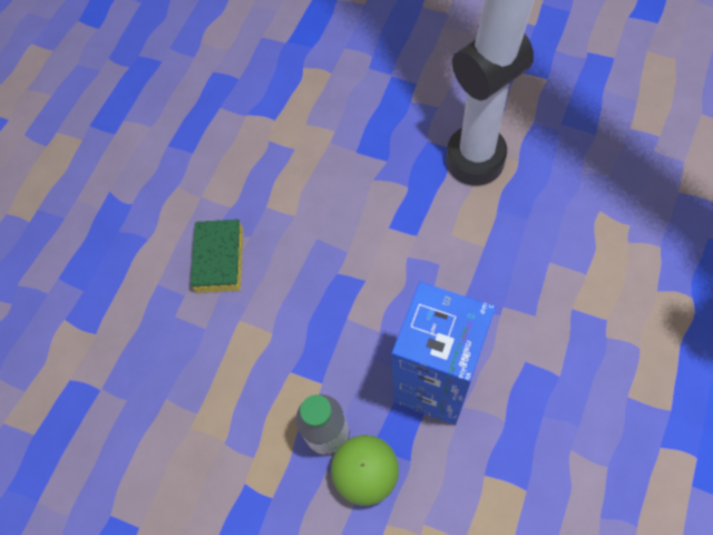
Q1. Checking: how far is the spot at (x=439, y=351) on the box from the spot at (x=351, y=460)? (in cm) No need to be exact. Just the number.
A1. 17

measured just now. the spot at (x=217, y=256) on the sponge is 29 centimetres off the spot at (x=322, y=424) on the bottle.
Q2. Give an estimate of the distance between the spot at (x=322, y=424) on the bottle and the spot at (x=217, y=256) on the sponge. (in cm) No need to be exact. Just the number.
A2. 29

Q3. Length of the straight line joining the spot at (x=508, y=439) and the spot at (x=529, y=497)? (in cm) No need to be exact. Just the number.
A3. 6

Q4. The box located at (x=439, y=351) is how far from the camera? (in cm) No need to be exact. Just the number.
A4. 63

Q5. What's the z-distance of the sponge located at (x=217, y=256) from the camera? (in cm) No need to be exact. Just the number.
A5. 87

